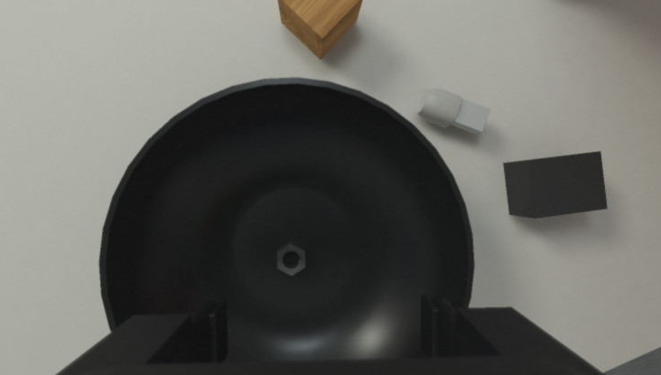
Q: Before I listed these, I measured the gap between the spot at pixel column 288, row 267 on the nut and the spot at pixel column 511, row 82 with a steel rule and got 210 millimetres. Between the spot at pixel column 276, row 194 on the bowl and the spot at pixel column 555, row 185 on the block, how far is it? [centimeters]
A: 18.6
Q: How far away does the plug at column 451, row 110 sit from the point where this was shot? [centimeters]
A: 24.2
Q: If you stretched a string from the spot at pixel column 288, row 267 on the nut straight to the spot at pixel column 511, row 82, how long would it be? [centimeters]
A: 21
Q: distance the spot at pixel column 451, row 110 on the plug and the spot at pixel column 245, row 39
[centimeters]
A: 15.2
